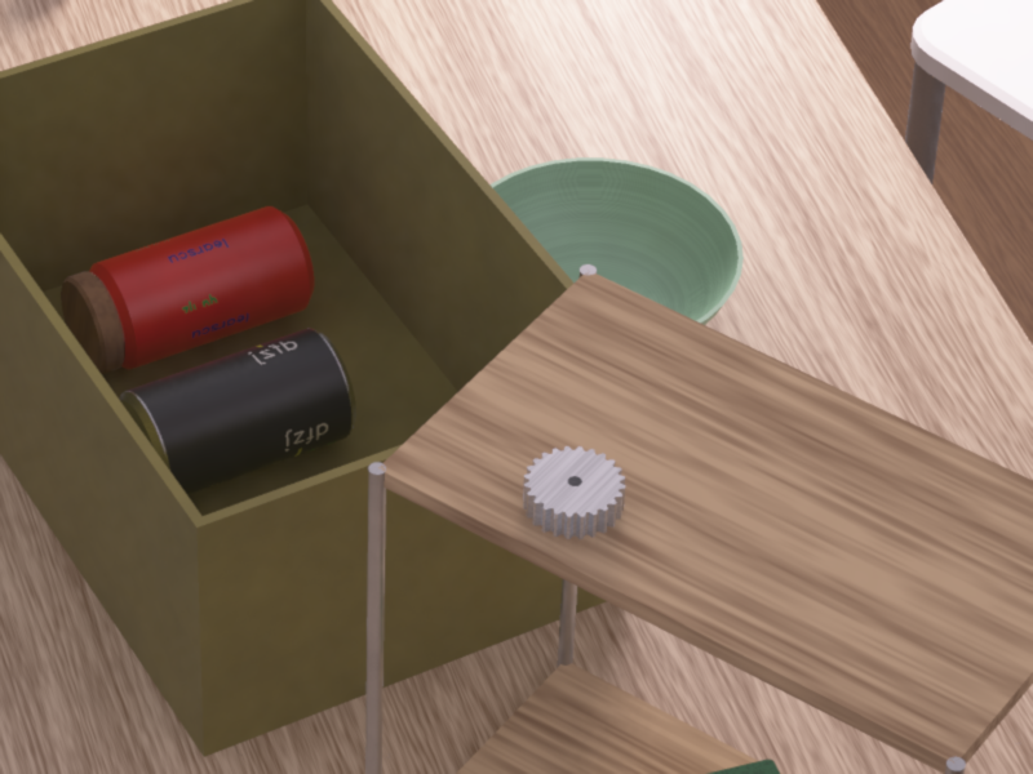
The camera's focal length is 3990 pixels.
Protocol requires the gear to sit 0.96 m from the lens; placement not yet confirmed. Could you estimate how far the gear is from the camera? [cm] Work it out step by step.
Physical span ≈ 4.6 cm
Edges: (523, 492), (624, 492)
Apparent span = 624 - 523 = 101 px
Depth = focal length × physical span / apparent span = 3990 × 4.6 / 101 = 181.7 cm
